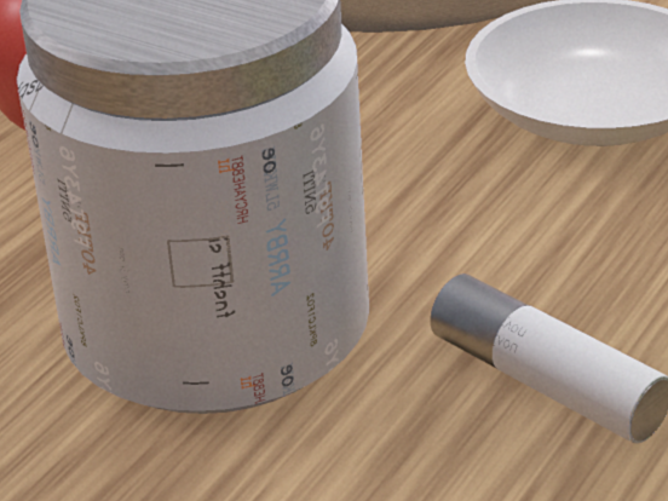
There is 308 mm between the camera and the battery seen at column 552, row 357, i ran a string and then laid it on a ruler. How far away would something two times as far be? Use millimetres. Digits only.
616

